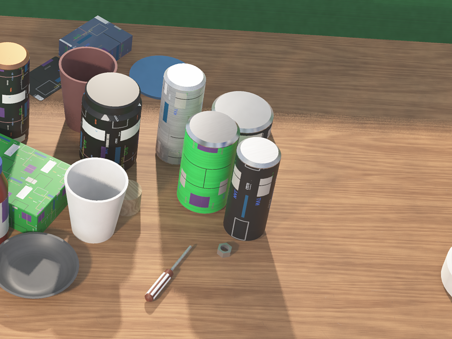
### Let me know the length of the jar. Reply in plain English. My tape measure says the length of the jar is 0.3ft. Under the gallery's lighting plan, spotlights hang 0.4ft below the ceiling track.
Using the given value, 0.3ft.

